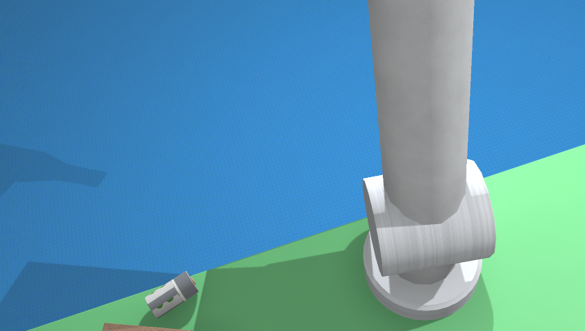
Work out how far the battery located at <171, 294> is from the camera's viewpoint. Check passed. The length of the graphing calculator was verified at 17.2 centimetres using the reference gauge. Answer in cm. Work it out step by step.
True span ≈ 5.1 cm
Opposite edges: (150, 308), (193, 280)
Apparent span = √((193 − 150)² + (308 − 280)²) = 51 px
Focal length ≈ 600 px
Distance = focal length × true span ÷ apparent span = 600 × 5.1 ÷ 51 = 60.0 cm
